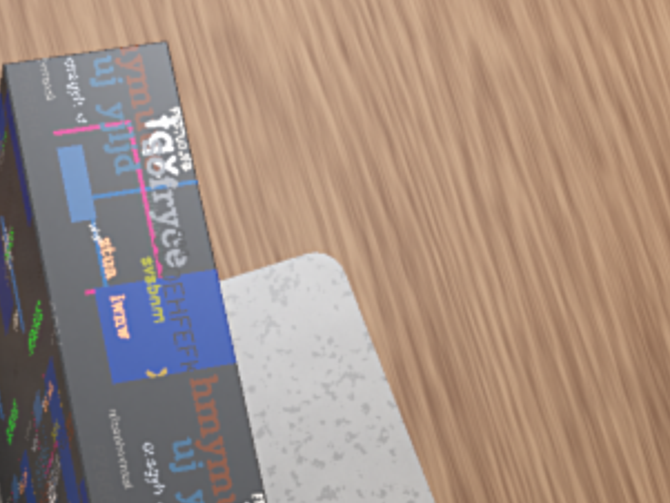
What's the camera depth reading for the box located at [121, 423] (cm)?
74.5

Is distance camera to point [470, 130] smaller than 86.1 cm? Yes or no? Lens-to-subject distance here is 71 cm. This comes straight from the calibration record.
yes

